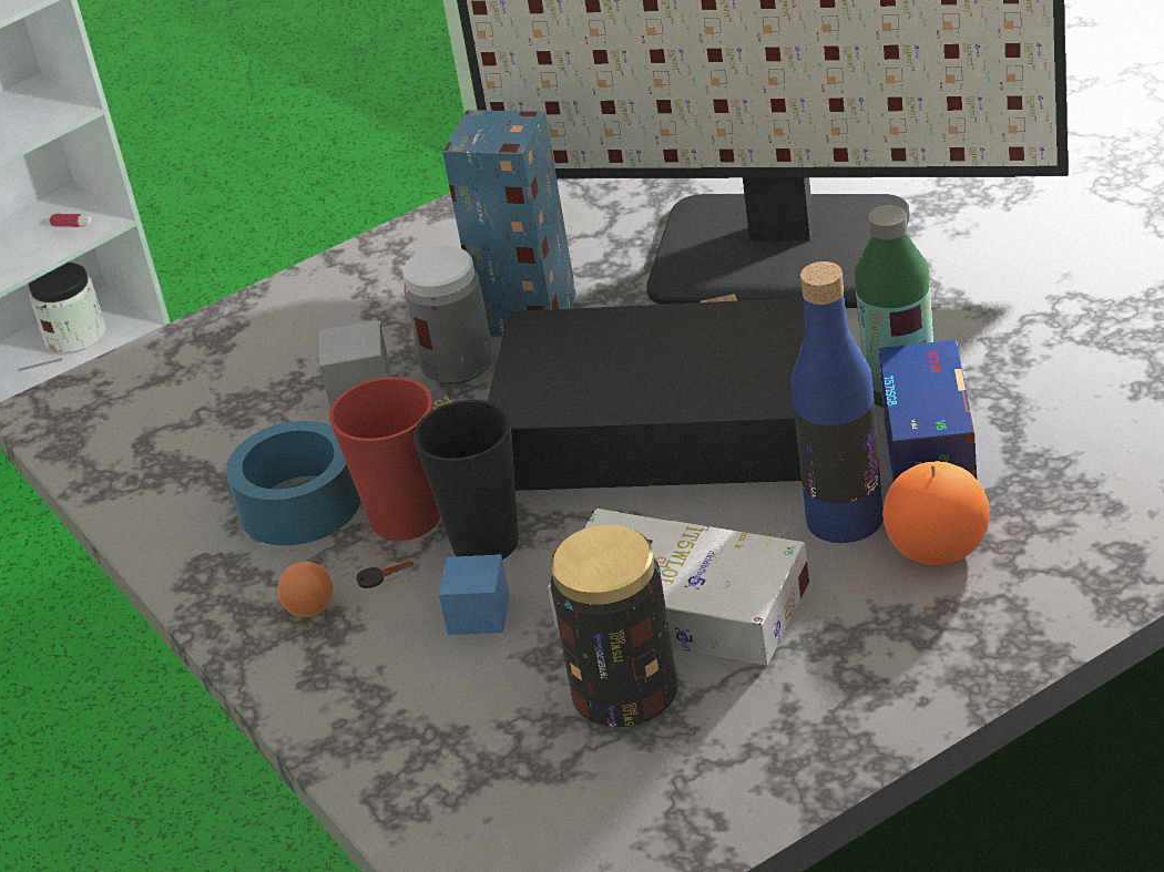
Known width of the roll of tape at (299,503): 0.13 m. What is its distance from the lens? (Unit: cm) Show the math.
Actual size = 13.0 cm (given)
Edges: (235, 506), (345, 462)
Size in pixels = sqrt((345 - 235)**2 + (506 - 462)**2) = 118 px
Focal length ~ 2510 px
Distance from the camera = focal length * actual size / size in pixels = 2510 * 13.0 / 118 = 276.5 cm
